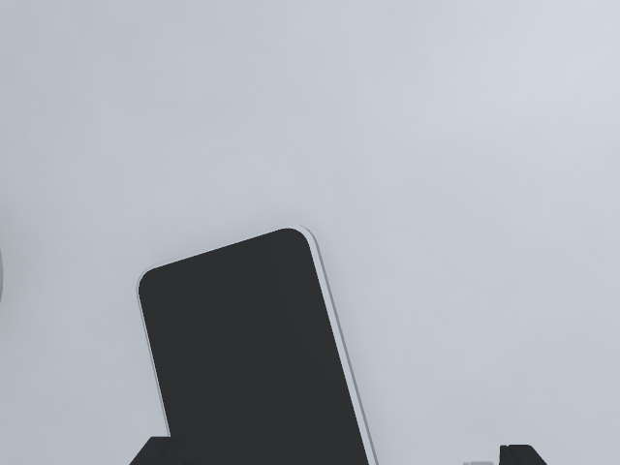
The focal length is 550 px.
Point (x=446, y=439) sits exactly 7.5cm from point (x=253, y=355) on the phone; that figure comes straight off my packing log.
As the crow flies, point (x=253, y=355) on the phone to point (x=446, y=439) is 7.5cm.
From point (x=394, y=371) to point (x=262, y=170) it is 9.2cm.
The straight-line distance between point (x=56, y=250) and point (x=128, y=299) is 4.1cm.
